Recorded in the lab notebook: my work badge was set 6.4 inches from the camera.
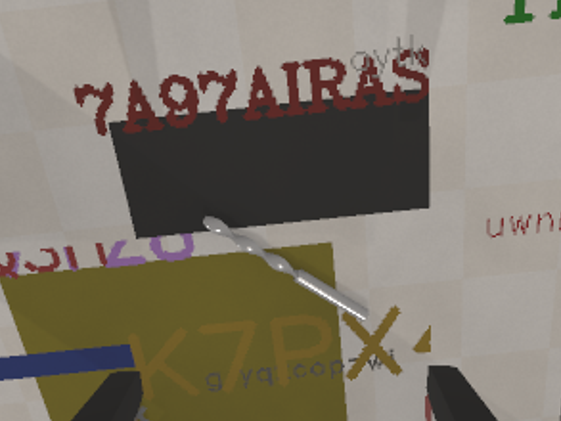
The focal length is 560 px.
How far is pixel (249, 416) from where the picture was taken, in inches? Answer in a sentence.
Pixel (249, 416) has a depth from the camera of 6.8 inches.
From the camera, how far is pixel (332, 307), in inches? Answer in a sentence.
Along the camera's viewing axis, pixel (332, 307) is 6.3 inches out.
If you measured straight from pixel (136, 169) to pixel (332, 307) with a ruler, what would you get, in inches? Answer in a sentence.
A straight line from pixel (136, 169) to pixel (332, 307) would be 2.6 inches long.
